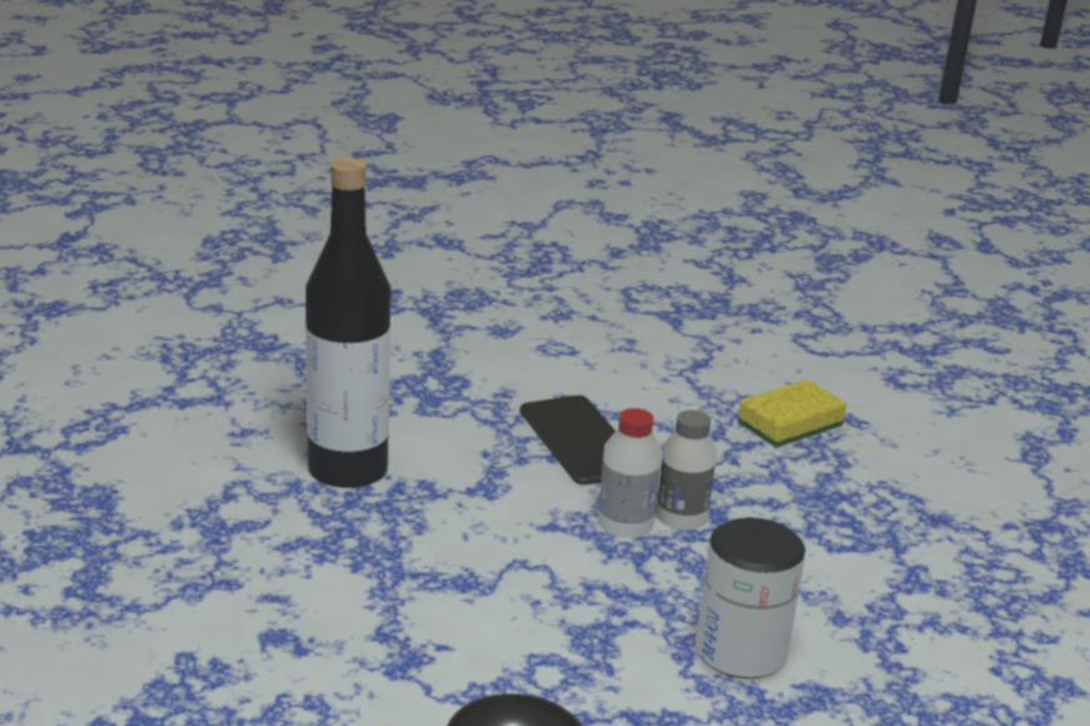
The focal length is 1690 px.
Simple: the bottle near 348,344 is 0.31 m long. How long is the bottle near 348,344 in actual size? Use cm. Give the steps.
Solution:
Real span ~ 31.0 cm (as stated)
There's nothing to calculate: the length is 31.0 cm.
